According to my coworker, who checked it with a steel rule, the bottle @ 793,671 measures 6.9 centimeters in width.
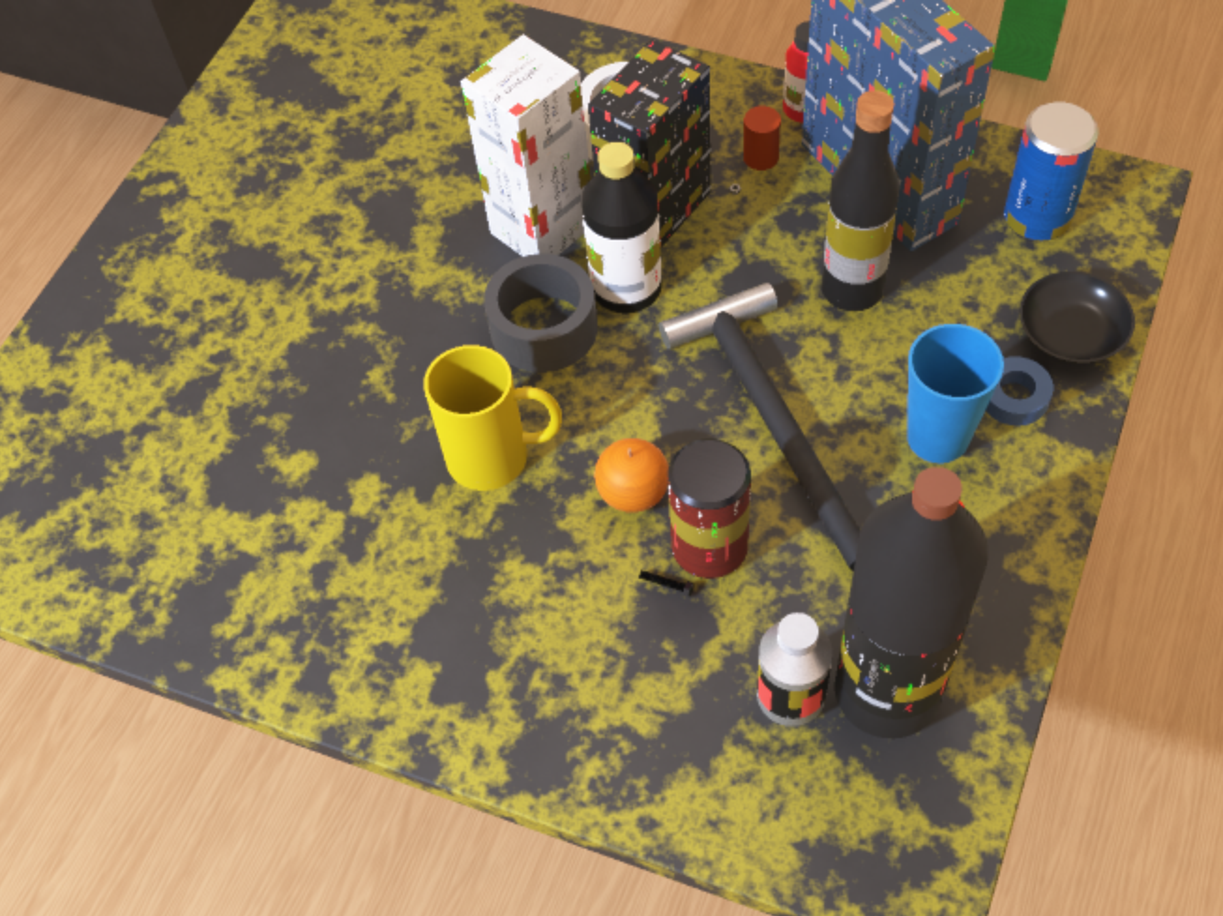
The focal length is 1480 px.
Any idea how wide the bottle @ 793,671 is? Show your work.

Physical size ≈ 6.9 cm, as given
There's nothing to calculate: the width is 6.9 cm.
